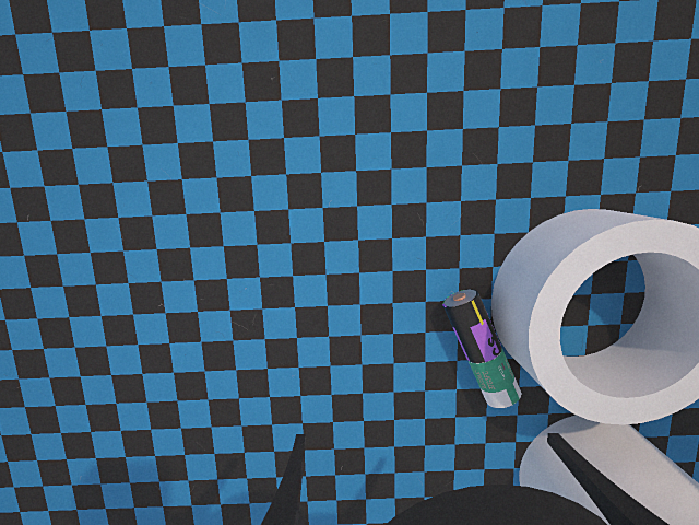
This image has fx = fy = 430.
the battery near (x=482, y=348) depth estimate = 0.249 m.
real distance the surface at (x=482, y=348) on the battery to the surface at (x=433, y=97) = 0.141 m.
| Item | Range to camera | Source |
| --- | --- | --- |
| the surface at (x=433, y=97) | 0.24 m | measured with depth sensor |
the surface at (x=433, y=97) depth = 0.24 m.
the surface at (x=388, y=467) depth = 0.292 m.
